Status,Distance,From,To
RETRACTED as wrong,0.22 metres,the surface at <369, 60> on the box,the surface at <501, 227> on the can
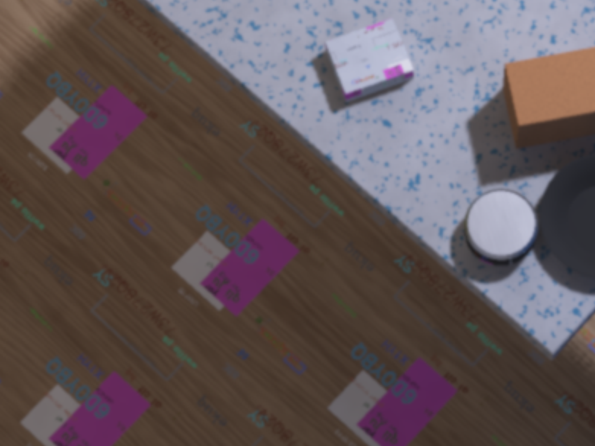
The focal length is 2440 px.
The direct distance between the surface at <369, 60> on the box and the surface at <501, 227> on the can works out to 0.26 metres.
